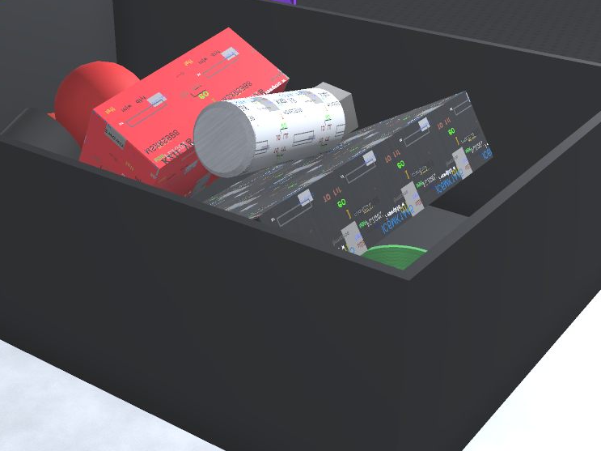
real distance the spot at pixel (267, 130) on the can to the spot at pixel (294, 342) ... 0.177m
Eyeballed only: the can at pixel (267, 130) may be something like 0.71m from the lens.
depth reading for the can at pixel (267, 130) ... 0.704m
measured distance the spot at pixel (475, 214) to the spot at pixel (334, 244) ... 0.105m
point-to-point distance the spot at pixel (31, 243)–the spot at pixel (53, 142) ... 0.178m
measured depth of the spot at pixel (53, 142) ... 0.858m
